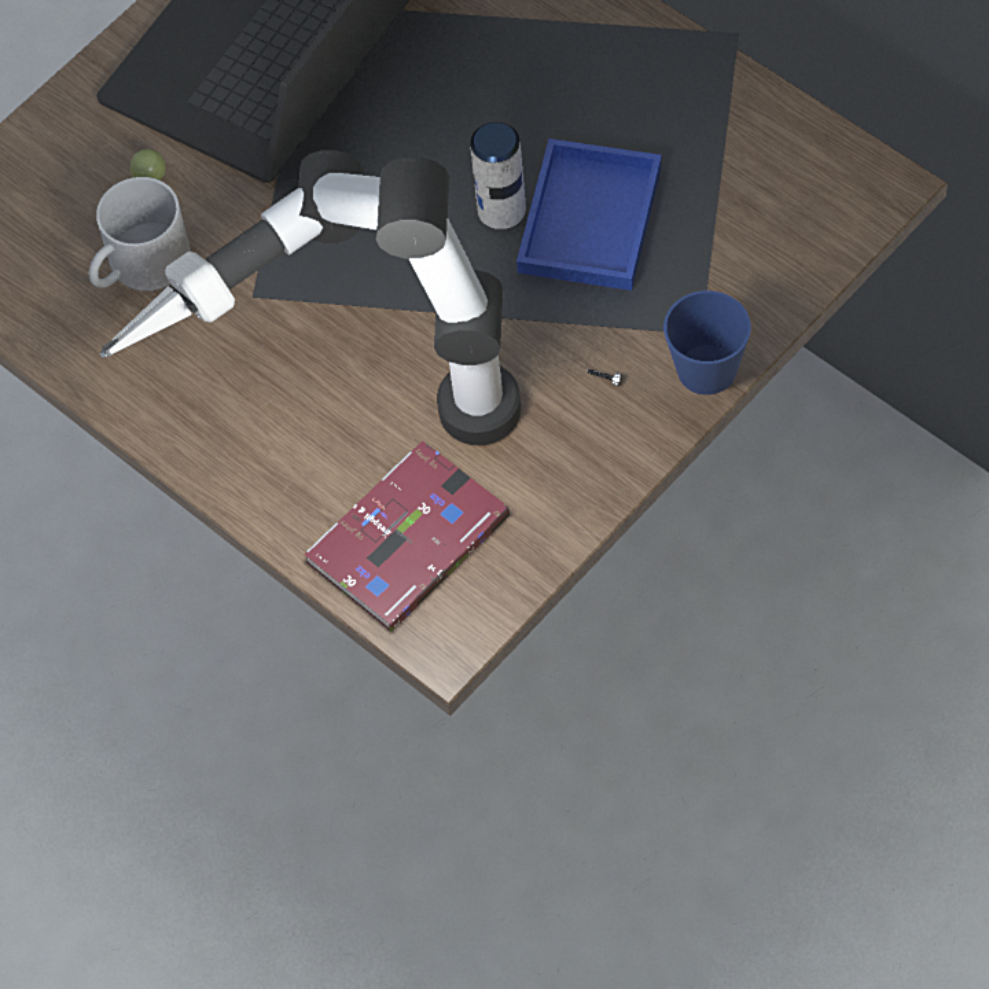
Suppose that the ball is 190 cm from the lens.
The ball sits 190 cm from the camera.
